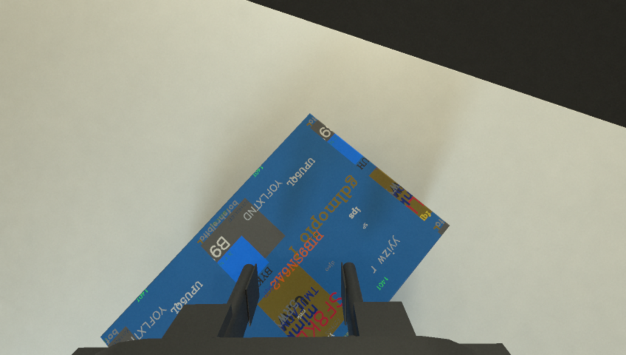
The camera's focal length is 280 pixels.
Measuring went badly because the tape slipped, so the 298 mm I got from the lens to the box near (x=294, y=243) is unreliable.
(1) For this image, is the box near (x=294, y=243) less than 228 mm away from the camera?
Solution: yes
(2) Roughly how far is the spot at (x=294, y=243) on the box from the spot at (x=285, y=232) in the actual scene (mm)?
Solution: around 8 mm
